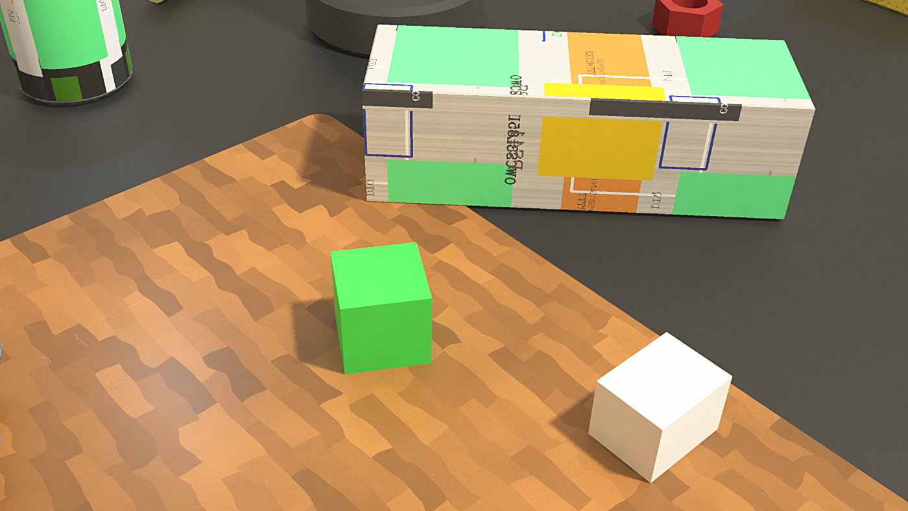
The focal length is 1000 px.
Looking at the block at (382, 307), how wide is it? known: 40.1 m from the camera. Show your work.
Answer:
40.1 m can't be right, so I'll go by the picture.
Distance from the camera ≈ 40.1 cm
Endpoints: (335, 313), (431, 302)
Span in pixels = √((431 - 335)² + (313 - 302)²) = 97 px
Real span = distance from the camera · span in pixels / focal length = 40.1 · 97 / 1000 = 3.9 cm
